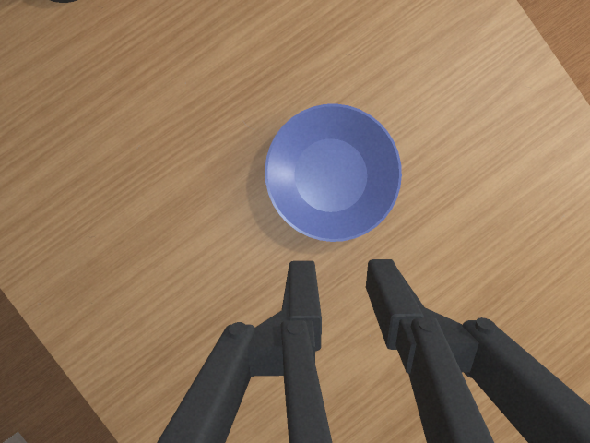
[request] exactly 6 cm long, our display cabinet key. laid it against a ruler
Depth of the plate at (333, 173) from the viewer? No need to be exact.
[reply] Roughly 38 cm from the viewpoint.
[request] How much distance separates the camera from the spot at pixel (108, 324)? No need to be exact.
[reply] Somewhere near 37 cm.
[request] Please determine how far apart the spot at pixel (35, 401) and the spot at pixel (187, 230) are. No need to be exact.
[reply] It's about 114 cm.
